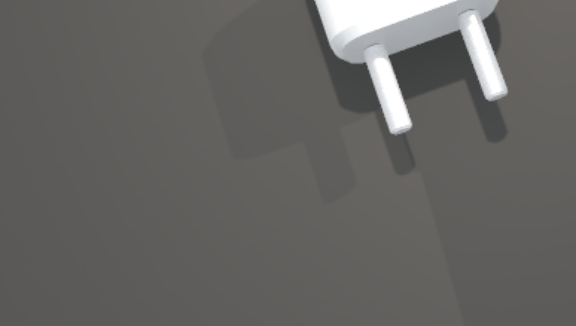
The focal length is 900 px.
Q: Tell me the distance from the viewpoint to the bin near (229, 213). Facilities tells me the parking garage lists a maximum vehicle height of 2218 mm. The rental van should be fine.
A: approx. 184 mm
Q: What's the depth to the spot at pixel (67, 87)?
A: approx. 196 mm
